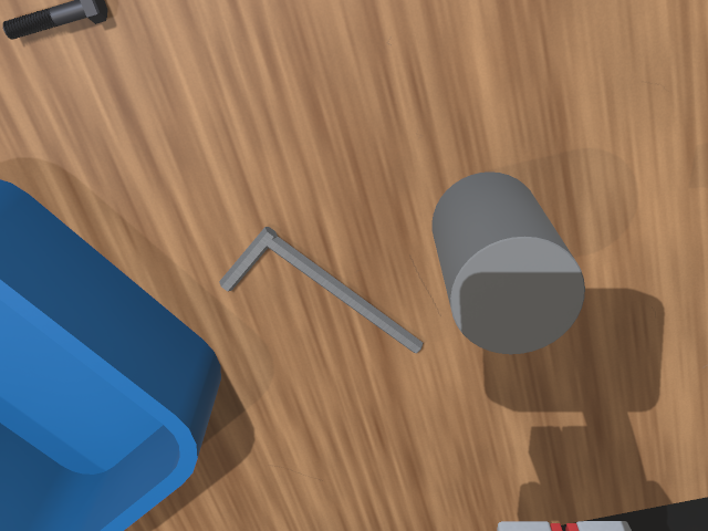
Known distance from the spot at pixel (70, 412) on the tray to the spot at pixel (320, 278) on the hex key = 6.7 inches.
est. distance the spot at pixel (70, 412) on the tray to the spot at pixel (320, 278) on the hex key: 6.7 inches
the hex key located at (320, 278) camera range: 14.3 inches
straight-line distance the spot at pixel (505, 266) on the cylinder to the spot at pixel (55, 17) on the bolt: 8.6 inches
